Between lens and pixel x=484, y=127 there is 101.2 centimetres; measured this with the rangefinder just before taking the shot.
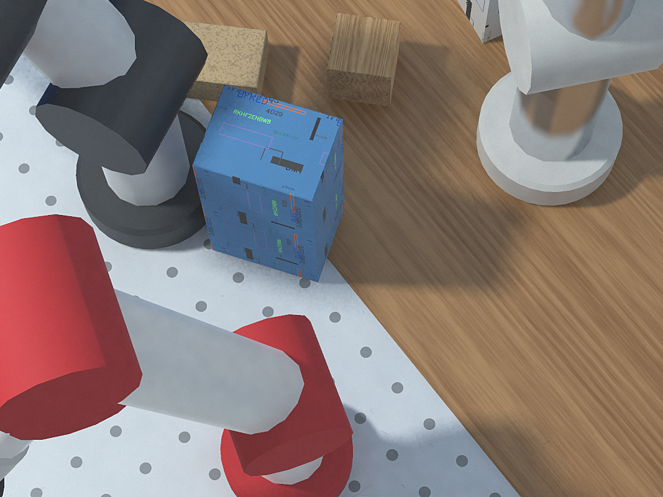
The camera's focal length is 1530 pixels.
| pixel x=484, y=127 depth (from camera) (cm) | 101.2 |
